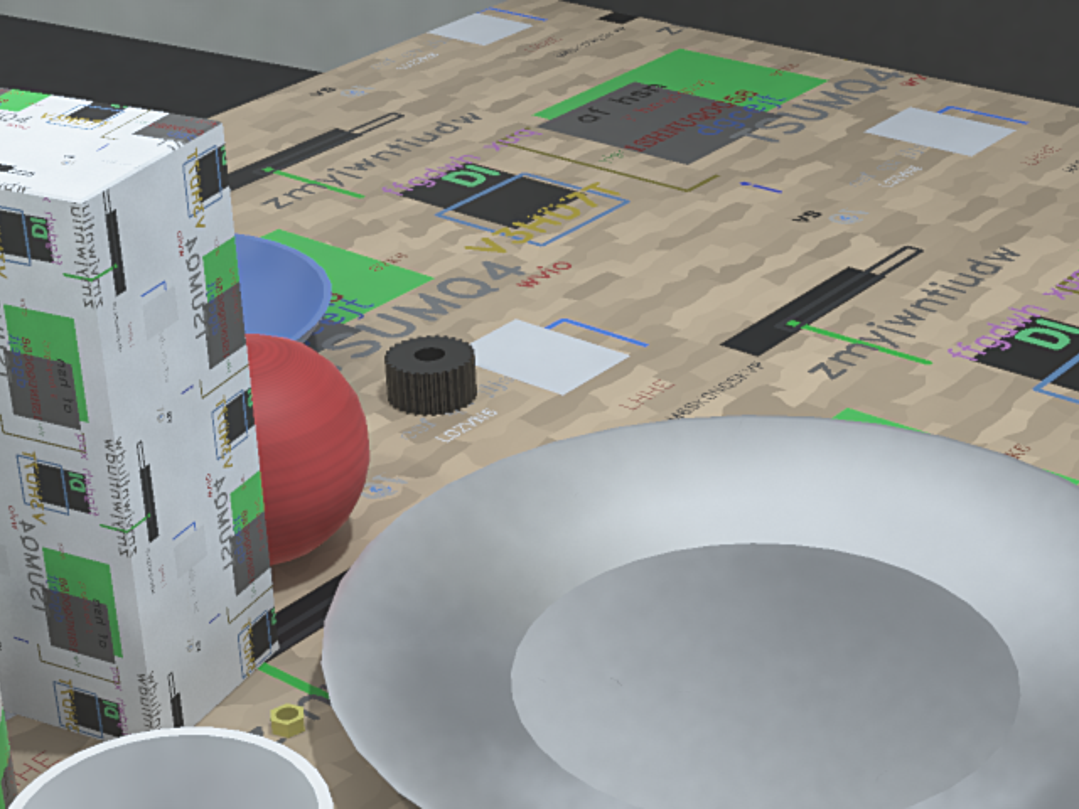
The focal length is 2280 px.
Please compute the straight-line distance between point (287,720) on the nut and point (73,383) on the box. About 0.126 m apart.
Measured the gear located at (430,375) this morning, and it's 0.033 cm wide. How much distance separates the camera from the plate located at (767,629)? That's 0.706 m.
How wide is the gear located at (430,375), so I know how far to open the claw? 0.033 cm can't be right. It looks like about 0.033 m.
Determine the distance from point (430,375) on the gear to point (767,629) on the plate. roughly 0.194 m
